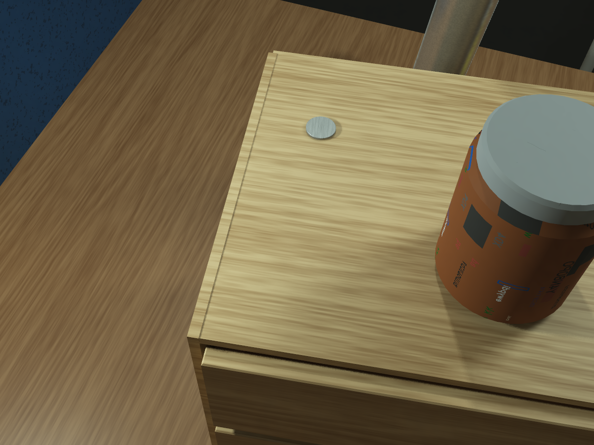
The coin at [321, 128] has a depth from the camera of 0.49 m.
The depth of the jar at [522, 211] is 0.327 m.
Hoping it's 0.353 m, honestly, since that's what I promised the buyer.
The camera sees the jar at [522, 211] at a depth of 0.327 m.
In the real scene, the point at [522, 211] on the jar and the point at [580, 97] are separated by 0.236 m, point to point.
